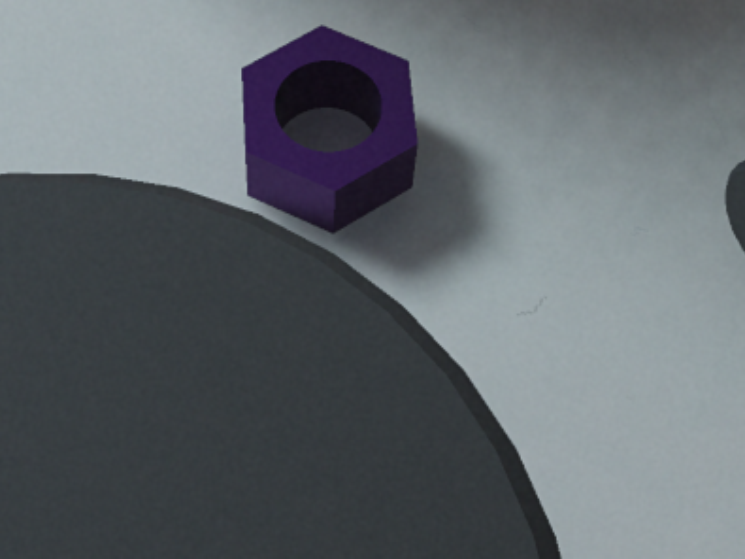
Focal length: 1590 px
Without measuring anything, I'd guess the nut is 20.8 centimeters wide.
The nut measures 2.6 centimeters across.
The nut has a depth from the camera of 24.9 centimeters.
